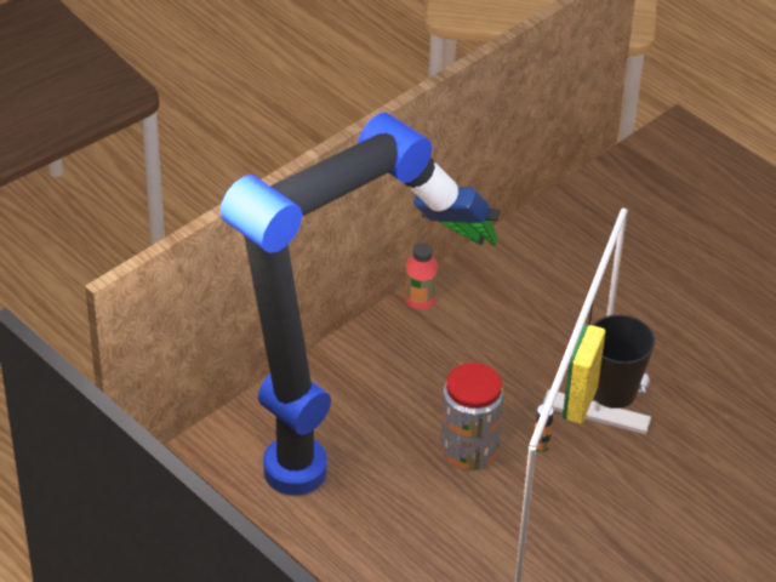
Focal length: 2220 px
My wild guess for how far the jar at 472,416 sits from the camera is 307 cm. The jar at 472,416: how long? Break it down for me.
Distance ≈ 319.8 cm
Edges: (468, 469), (475, 363)
Apparent size = √((475 - 468)² + (469 - 363)²) = 106 px
Actual size = distance · apparent size / focal length = 319.8 · 106 / 2220 = 15.3 cm
